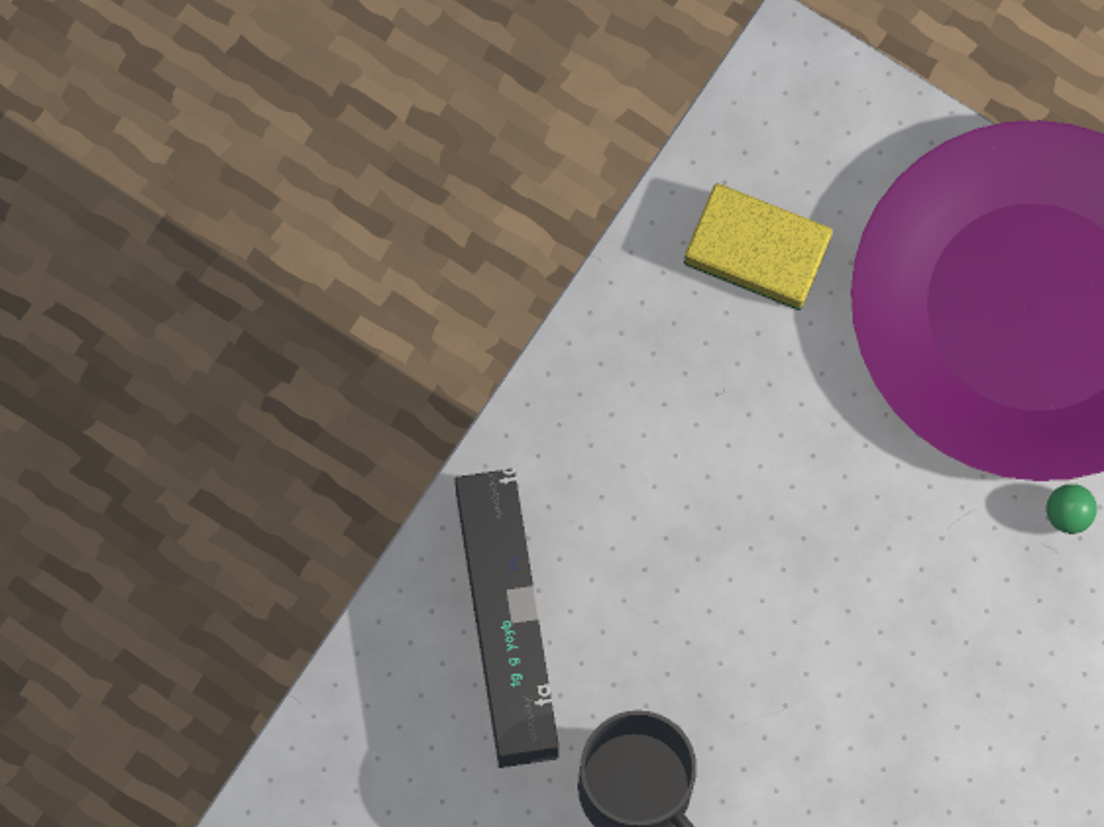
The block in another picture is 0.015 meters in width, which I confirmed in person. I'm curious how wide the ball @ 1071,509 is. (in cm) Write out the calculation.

Distance from the camera ≈ 325.4 cm
Edges: (1054, 491), (1089, 526)
Size in pixels = √((1089 − 1054)² + (526 − 491)²) = 49 px
Focal length ≈ 4660 px
Actual size = distance from the camera × size in pixels ÷ focal length = 325.4 × 49 ÷ 4660 = 3.4 cm
